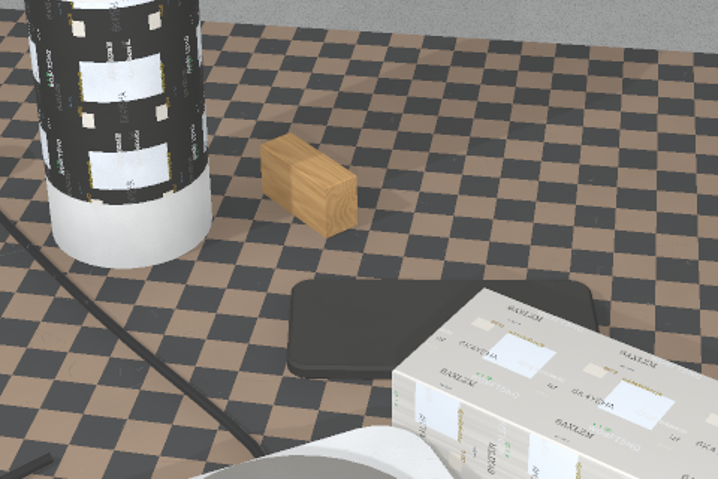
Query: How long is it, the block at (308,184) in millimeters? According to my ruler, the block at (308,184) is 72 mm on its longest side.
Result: 72 mm
